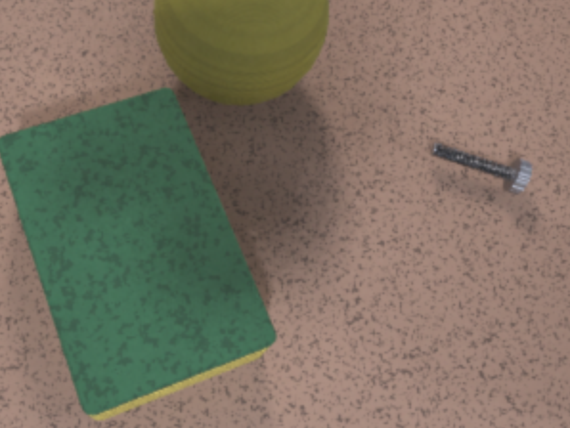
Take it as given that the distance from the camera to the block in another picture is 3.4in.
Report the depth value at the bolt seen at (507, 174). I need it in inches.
The bolt seen at (507, 174) sits about 10.8in away.
